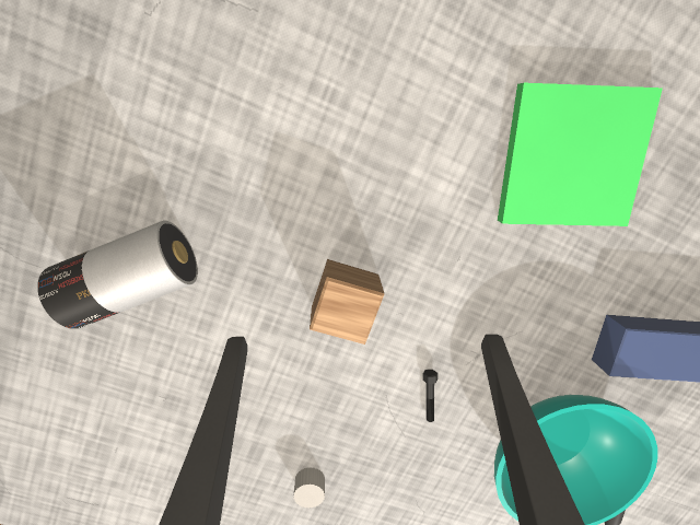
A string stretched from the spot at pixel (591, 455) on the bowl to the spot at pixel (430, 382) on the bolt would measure 121 mm.
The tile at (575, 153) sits 202 mm from the camera.
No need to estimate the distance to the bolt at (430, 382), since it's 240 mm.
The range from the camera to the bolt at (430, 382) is 240 mm.
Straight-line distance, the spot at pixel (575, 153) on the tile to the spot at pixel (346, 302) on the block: 132 mm.
